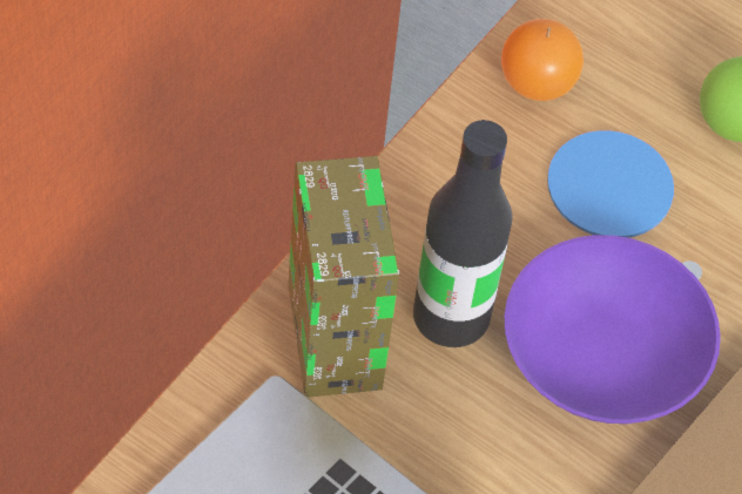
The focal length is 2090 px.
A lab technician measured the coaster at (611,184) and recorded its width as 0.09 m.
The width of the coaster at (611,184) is 0.09 m.
